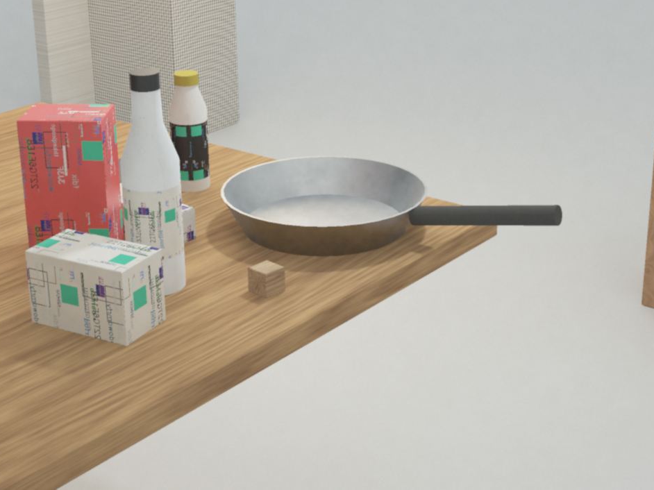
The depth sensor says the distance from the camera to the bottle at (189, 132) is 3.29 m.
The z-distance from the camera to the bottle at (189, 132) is 3.29 m.
